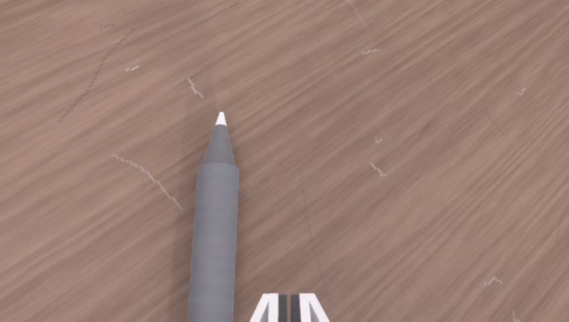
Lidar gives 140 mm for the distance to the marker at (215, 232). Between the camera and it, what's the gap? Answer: 140 mm
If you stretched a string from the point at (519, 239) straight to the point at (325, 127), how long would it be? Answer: Around 83 mm
